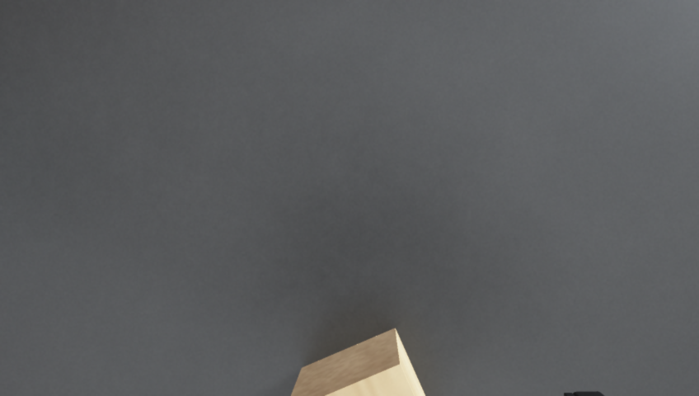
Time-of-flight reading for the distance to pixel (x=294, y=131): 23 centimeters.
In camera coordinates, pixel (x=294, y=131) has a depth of 23 centimeters.
